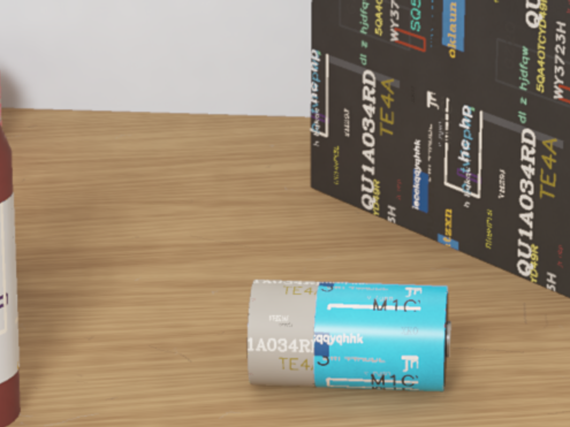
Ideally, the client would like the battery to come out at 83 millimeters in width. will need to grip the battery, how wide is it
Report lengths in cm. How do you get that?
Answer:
Depth ≈ 89.8 cm
Edge pixels: (347, 387), (351, 283)
Apparent size = √((351 - 347)² + (387 - 283)²) = 104 px
Focal length ≈ 2900 px
True size = depth · apparent size / focal length = 89.8 · 104 / 2900 = 3.2 cm
